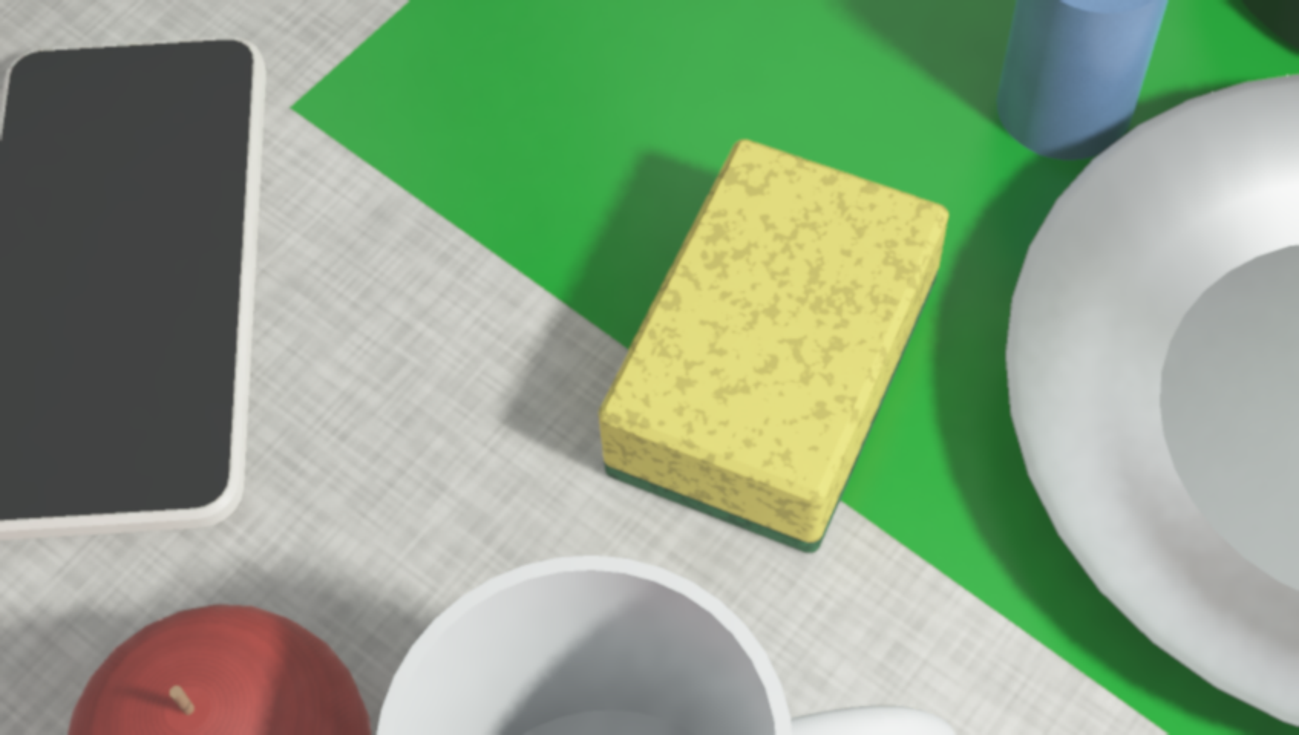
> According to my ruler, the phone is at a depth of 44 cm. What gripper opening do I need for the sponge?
about 5.3 cm
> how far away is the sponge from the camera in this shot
about 40.2 cm
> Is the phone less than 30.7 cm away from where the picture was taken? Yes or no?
no
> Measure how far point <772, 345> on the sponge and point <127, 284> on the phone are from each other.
about 14.9 cm
